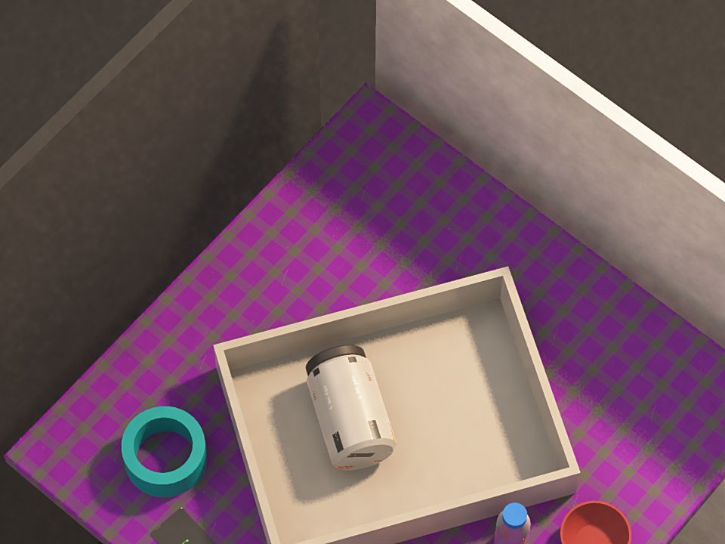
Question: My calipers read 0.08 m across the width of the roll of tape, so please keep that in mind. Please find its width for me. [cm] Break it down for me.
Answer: Physical span = 8.0 cm (as stated)
There's nothing to calculate: the width is 8.0 cm.
